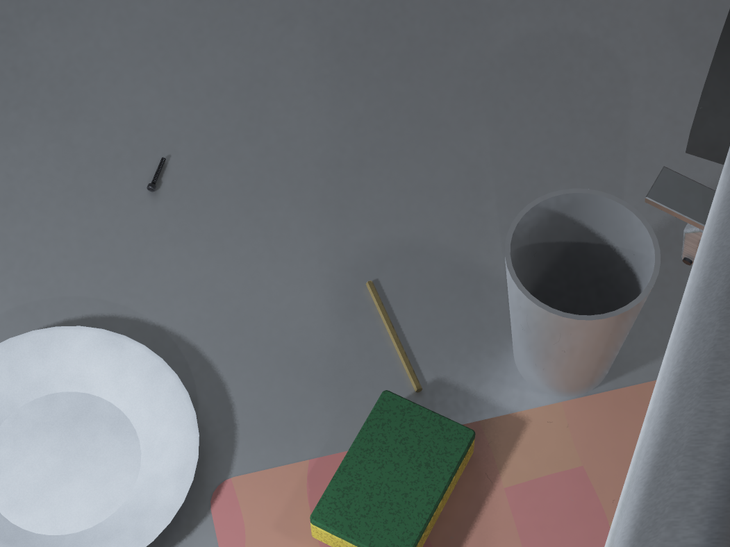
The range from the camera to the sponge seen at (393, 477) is 896 millimetres.
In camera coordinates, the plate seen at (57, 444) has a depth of 935 millimetres.
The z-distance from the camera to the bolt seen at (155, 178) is 1031 millimetres.
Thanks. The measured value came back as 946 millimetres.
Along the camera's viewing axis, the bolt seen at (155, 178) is 946 millimetres out.
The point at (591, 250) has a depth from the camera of 849 millimetres.
